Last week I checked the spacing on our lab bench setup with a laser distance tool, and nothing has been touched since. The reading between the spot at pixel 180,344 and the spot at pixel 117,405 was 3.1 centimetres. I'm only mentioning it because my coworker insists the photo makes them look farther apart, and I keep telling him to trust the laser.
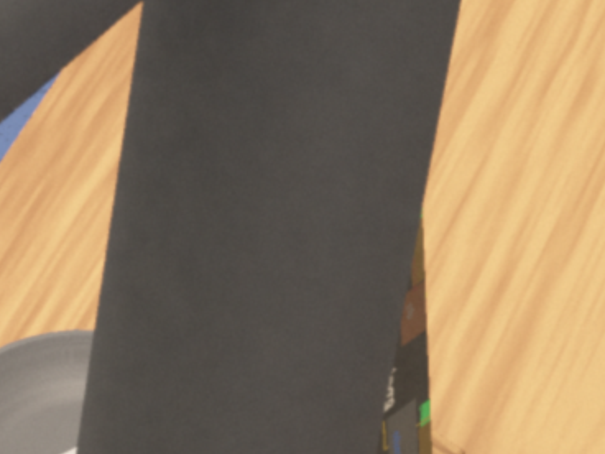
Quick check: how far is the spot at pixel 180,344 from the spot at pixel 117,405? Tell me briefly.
You said it's 3.1 centimetres.
